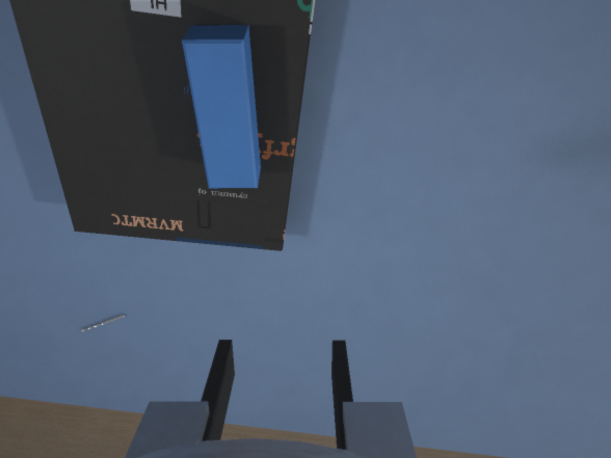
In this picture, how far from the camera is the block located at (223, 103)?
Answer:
21.3 centimetres.
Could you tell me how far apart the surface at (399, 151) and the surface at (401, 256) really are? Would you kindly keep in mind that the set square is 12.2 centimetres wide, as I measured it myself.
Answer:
9.5 centimetres.
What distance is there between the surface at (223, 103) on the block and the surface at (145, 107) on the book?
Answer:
5.5 centimetres.
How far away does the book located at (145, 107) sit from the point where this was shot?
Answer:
24.1 centimetres.
